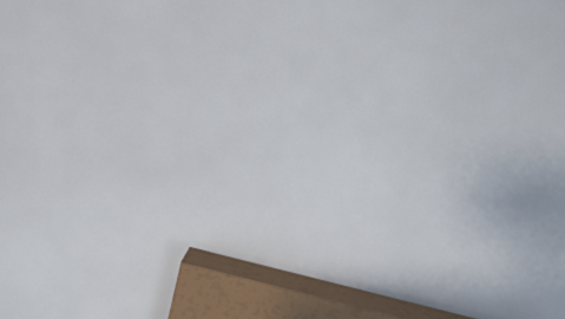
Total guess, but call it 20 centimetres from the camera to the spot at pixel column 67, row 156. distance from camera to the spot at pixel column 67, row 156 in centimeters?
It's 24.5 centimetres away.
